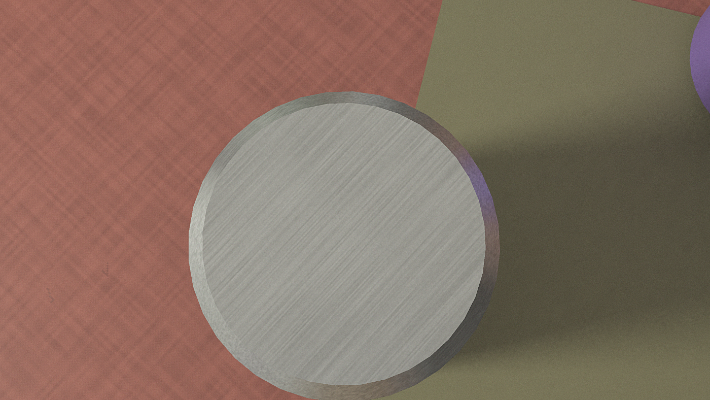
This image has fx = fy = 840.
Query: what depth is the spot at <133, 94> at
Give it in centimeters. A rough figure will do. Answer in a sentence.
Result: The z-distance from the camera to the spot at <133, 94> is 32 cm.
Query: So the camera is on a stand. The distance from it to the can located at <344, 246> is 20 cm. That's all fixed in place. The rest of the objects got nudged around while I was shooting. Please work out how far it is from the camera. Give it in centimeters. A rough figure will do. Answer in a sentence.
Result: Seen from the camera, the can located at <344, 246> lies at a depth of 20 cm.
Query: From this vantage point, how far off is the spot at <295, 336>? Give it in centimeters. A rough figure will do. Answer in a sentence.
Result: Seen from the camera, the spot at <295, 336> lies at a depth of 20 cm.
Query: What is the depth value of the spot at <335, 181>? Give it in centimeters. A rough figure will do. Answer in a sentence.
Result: The camera sees the spot at <335, 181> at a depth of 20 cm.
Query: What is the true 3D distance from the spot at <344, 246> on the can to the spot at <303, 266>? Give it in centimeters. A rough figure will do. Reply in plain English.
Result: Straight-line distance, the spot at <344, 246> on the can to the spot at <303, 266>: 1 cm.
